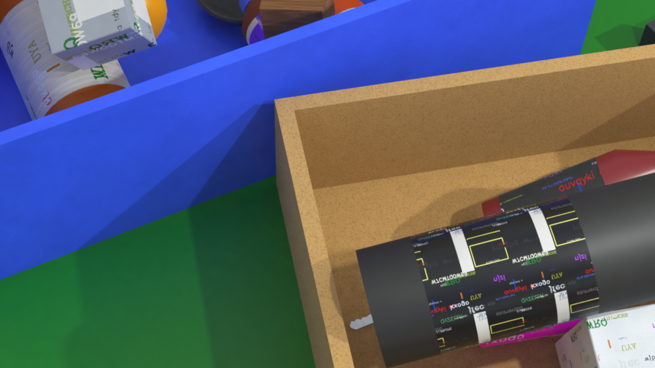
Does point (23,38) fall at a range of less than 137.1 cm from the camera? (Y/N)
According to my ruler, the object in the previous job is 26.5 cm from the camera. Y
